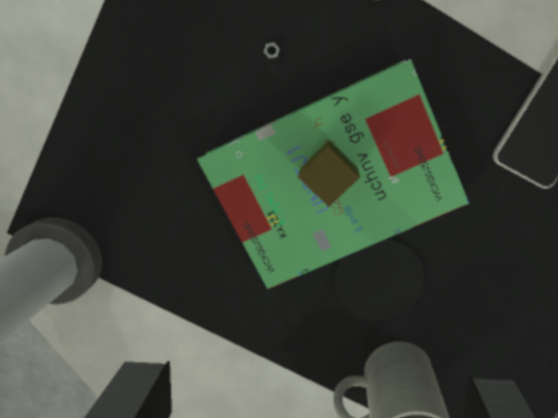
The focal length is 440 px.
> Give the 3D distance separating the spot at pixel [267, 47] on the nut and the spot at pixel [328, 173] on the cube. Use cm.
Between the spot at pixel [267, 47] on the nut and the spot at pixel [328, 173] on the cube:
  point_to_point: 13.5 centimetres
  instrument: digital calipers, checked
13.5
